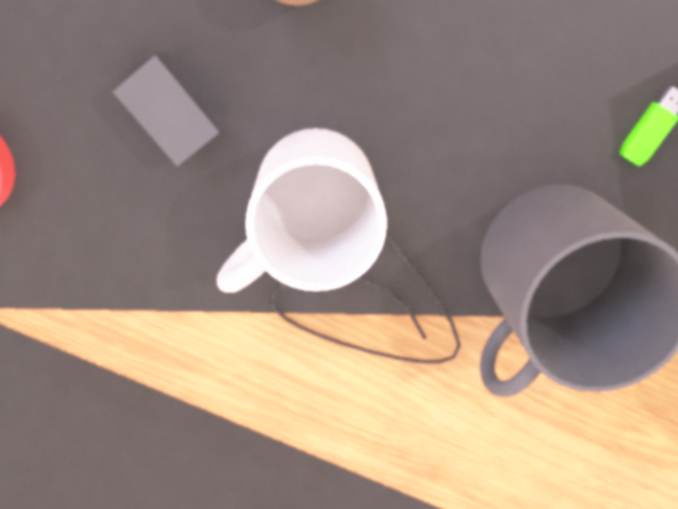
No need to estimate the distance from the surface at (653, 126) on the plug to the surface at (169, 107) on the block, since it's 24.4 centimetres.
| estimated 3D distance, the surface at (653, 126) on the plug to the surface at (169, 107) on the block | 24.4 centimetres |
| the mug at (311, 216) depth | 38.2 centimetres |
